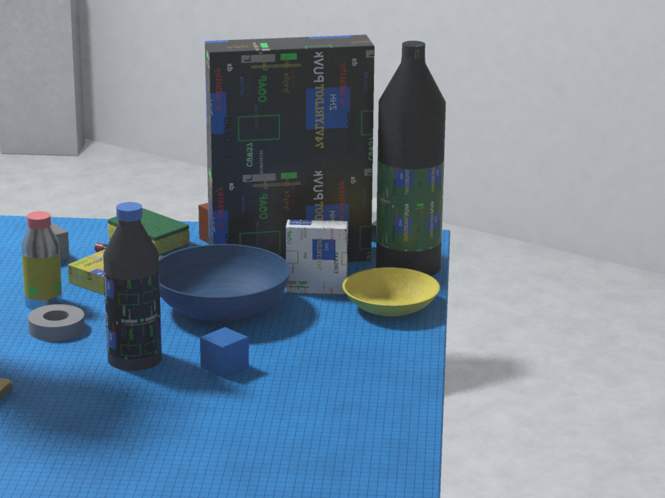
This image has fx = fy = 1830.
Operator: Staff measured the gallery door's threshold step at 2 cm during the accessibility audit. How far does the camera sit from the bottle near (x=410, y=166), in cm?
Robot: About 237 cm
